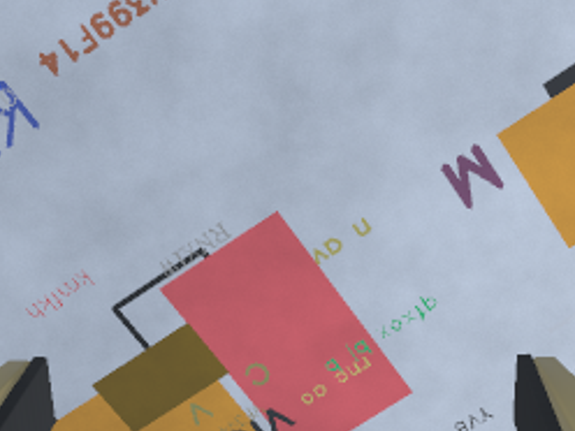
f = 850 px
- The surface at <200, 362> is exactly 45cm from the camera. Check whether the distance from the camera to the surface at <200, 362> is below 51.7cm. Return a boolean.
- true
